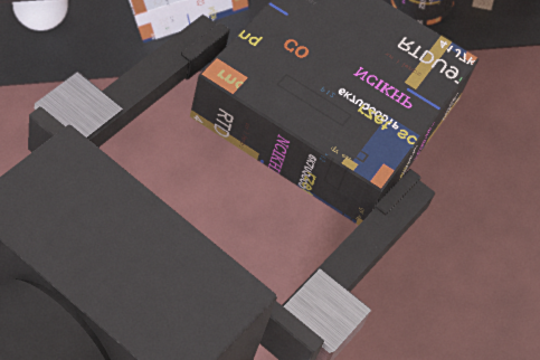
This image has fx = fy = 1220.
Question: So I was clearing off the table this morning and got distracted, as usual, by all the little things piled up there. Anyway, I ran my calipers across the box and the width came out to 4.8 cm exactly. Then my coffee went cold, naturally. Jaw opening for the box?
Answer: 4.8 cm

